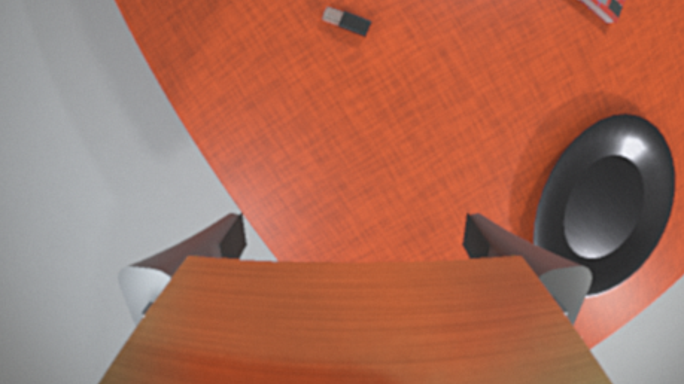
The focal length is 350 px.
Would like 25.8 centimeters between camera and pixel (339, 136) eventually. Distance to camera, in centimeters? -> 30.8 centimeters
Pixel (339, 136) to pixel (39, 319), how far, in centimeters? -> 223 centimeters
